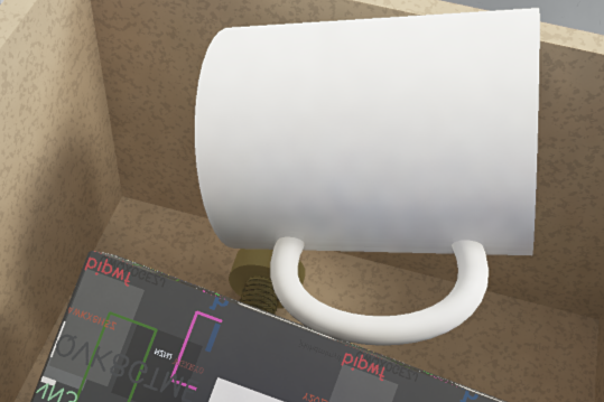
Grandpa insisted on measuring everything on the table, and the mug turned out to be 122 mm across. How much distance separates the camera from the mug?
285 mm
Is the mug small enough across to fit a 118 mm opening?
no
